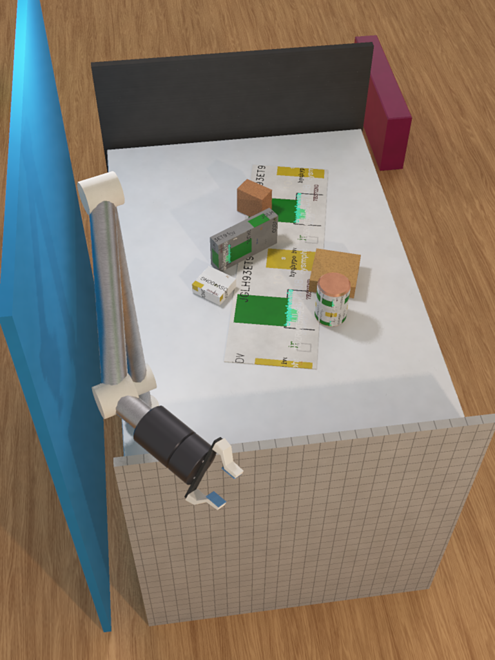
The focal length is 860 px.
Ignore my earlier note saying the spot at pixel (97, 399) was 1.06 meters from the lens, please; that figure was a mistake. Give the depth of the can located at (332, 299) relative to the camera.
Depth: 1.89 meters.
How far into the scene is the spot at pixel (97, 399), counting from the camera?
Estimated at 1.36 meters.
